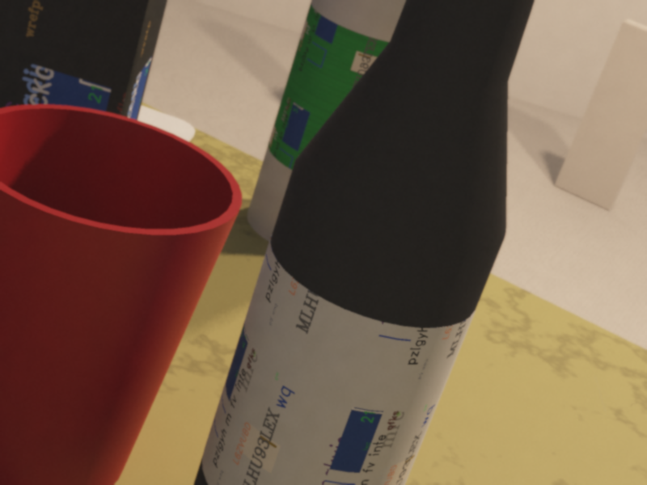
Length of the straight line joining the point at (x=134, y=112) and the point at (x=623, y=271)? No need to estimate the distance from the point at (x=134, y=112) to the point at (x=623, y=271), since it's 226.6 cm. 226.6 cm
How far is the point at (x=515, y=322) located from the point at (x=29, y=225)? 32.9 cm
